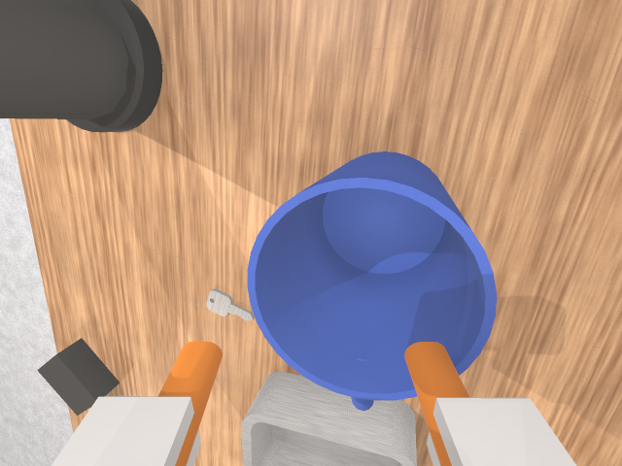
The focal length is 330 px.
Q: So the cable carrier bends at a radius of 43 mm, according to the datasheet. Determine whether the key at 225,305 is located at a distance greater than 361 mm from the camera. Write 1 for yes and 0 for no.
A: 0
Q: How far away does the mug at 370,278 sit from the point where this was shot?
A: 208 mm
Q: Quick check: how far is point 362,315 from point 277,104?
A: 135 mm
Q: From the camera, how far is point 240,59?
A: 201 mm
